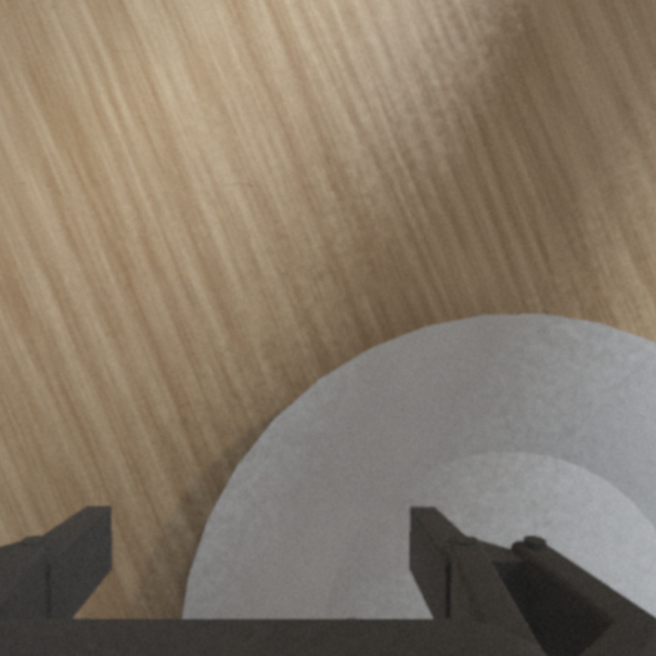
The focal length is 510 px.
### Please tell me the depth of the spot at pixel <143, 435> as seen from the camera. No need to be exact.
18 centimeters

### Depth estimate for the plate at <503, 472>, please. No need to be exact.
19 centimeters

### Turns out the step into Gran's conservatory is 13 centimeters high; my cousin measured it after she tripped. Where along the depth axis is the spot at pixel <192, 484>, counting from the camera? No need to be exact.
19 centimeters

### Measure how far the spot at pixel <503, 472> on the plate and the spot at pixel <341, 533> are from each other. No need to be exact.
6 centimeters

